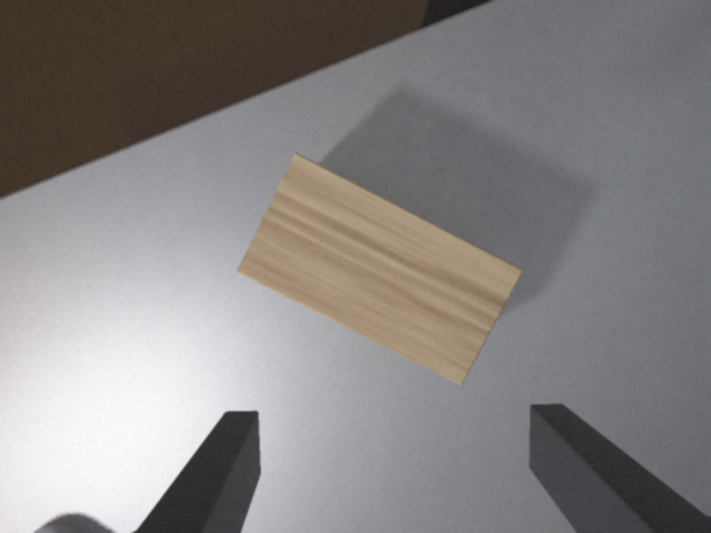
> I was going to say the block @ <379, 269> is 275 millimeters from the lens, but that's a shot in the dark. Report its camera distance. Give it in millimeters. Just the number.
230
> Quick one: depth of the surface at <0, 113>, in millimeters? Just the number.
1160
